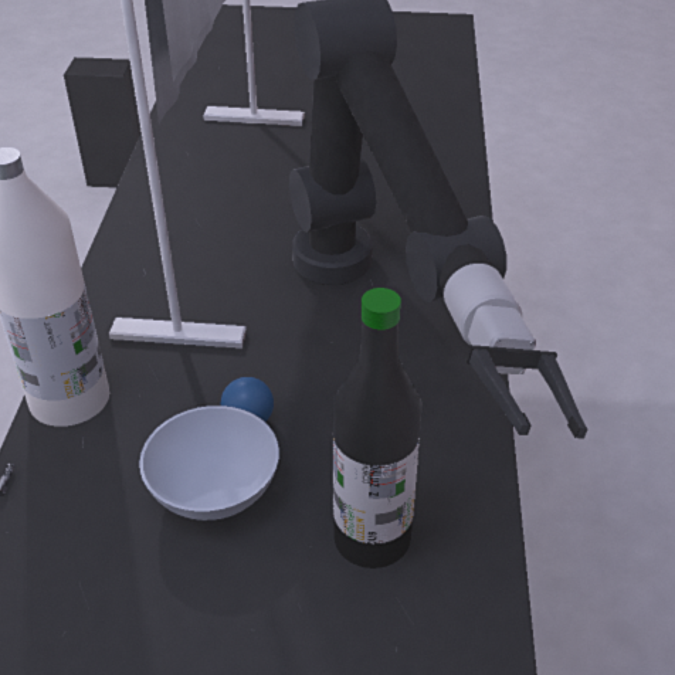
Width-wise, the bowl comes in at 126mm.
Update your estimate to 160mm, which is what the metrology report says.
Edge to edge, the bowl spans 160mm.
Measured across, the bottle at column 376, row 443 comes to 91mm.
